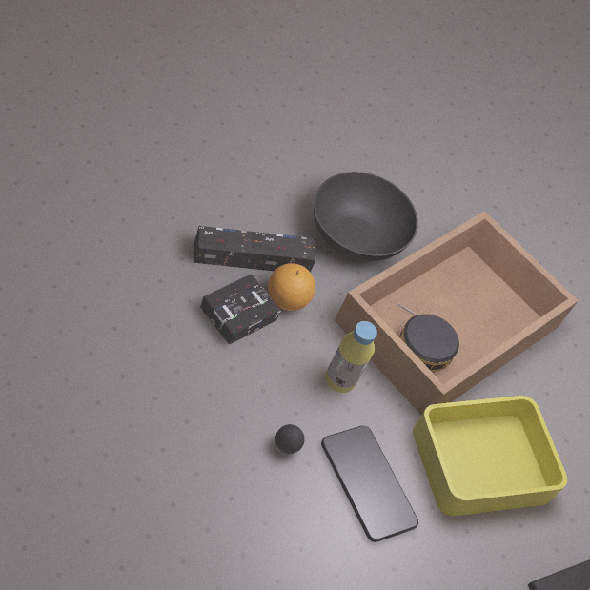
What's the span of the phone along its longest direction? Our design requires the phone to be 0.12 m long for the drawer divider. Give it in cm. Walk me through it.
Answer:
Depth ~ 153.3 cm
Endpoints: (344, 430), (396, 534)
Apparent span = sqrt((396 - 344)**2 + (534 - 430)**2) = 116 px
Focal length ~ 1130 px
Physical span = depth * apparent span / focal length = 153.3 * 116 / 1130 = 15.7 cm
